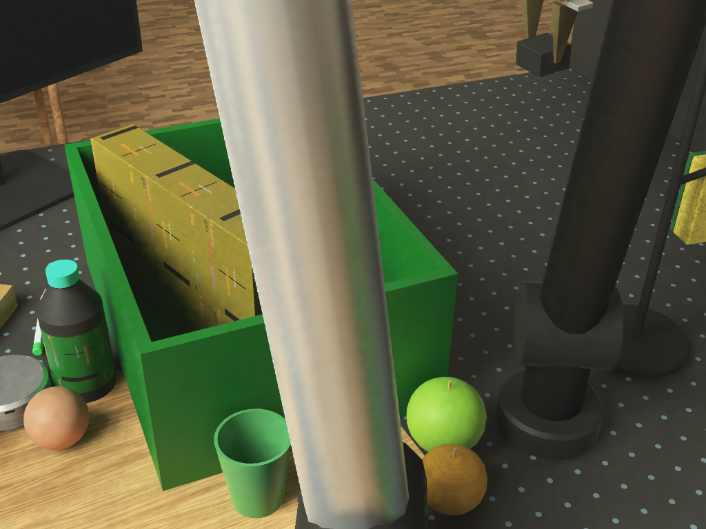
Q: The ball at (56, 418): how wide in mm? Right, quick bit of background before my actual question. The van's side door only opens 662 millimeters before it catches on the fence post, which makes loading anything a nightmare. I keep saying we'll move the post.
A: 60 millimeters
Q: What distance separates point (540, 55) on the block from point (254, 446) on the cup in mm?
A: 539 millimeters
